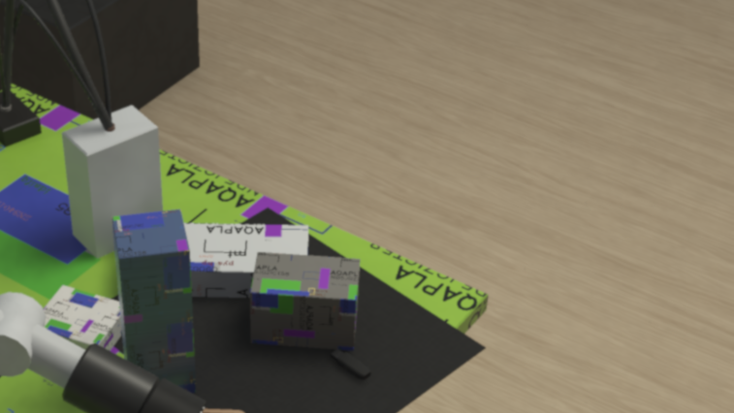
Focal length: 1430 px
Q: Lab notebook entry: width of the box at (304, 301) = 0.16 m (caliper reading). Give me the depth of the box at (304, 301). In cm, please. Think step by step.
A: Physical size = 16.0 cm (from the question)
Endpoints: (250, 297), (357, 304)
Size in the image = sqrt((357 - 250)**2 + (304 - 297)**2) = 107 px
Depth = focal length * physical size / size in the image = 1430 * 16.0 / 107 = 213.8 cm
